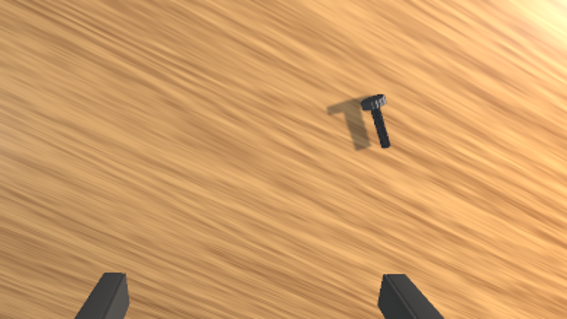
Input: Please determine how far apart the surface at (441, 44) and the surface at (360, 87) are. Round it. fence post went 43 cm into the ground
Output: 5 cm
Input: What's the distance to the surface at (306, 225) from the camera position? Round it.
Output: 26 cm
